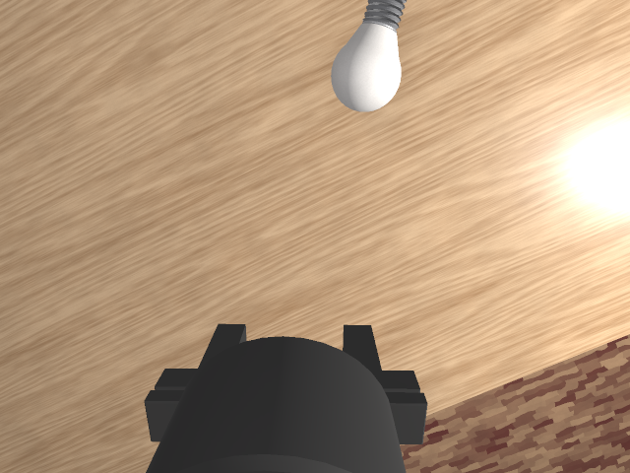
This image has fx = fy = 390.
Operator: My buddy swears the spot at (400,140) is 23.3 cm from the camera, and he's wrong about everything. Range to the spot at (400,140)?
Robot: Maybe 31.5 cm.
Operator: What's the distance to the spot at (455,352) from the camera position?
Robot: The depth is 36.9 cm.
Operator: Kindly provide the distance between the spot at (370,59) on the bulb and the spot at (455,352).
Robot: It comes to 27.1 cm.
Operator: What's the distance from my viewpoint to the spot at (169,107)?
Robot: Approximately 30.5 cm.
